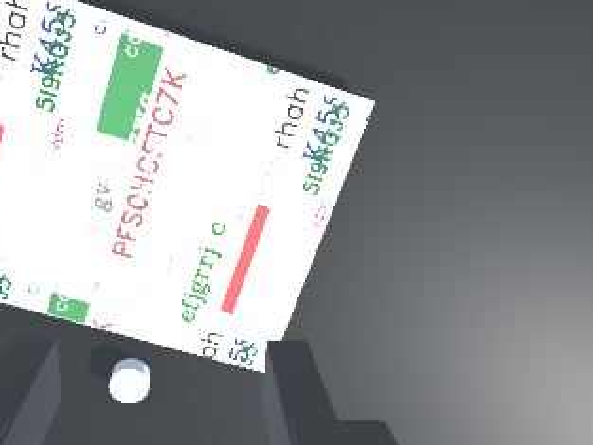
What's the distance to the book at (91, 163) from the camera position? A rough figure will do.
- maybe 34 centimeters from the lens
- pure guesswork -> roughly 25 centimeters
